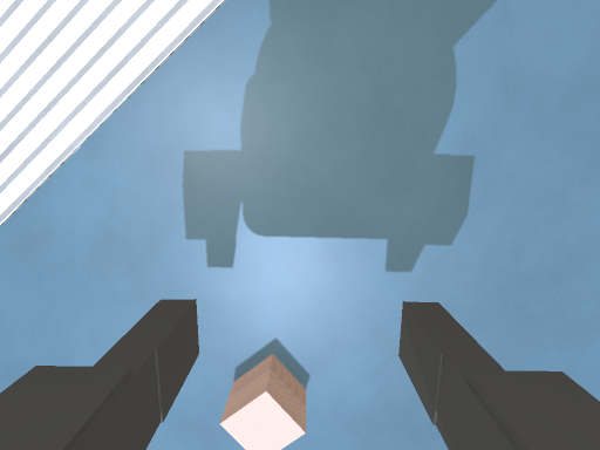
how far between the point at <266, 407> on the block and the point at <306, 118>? About 12.7 centimeters
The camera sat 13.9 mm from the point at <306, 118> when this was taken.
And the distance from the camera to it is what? Roughly 13.9 centimeters. The 13.9 mm figure must have the wrong number or unit.
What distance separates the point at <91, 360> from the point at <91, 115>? About 12.3 centimeters
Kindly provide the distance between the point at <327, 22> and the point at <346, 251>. About 9.8 centimeters
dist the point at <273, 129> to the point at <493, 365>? About 11.5 centimeters
